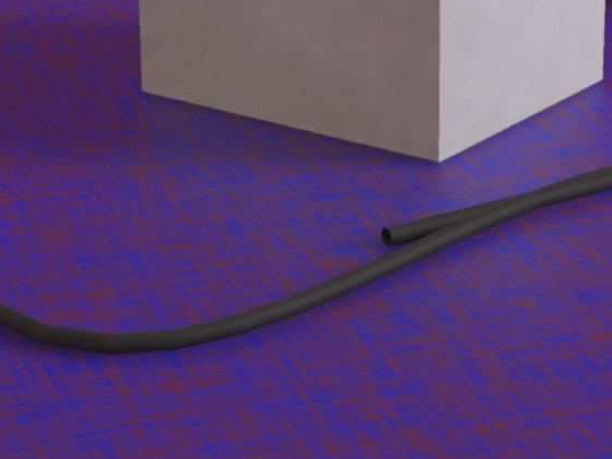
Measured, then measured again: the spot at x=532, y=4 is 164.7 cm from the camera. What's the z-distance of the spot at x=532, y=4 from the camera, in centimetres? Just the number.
164.7
